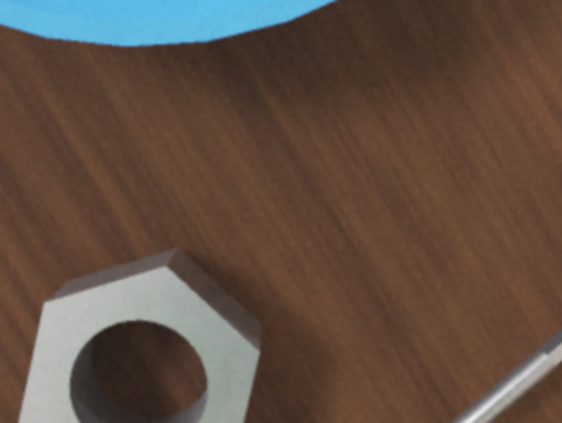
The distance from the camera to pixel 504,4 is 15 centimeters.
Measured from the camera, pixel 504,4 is 15 centimeters away.
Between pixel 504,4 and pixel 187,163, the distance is 5.5 centimeters.
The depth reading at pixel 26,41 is 15.1 centimeters.
